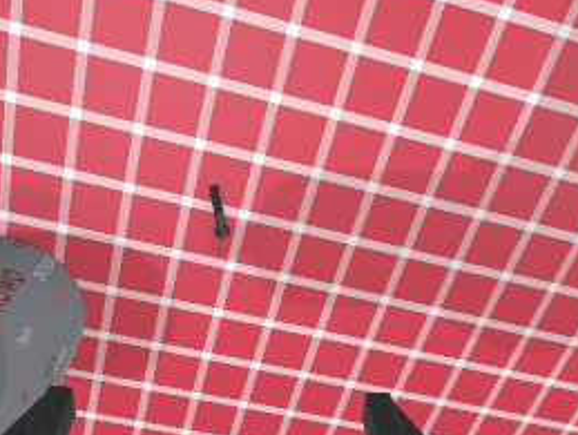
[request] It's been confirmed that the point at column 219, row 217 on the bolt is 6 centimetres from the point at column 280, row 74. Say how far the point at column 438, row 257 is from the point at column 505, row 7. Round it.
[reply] Approximately 10 centimetres
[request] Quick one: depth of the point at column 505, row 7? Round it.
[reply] Approximately 23 centimetres
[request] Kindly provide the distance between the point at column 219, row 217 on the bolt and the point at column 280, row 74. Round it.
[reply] 6 centimetres
